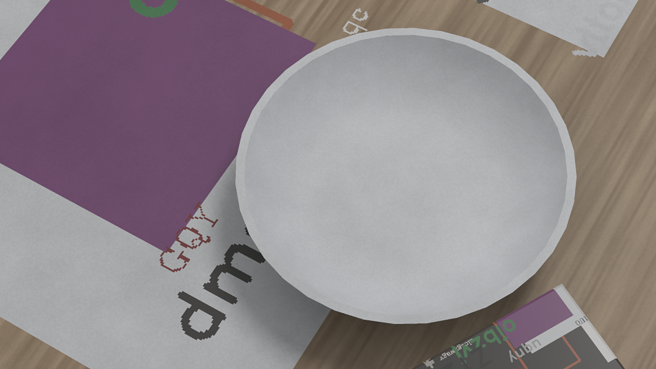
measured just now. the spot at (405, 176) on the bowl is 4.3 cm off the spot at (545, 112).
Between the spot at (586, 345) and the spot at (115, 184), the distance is 18 cm.
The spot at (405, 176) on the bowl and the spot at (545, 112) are 4.3 cm apart.
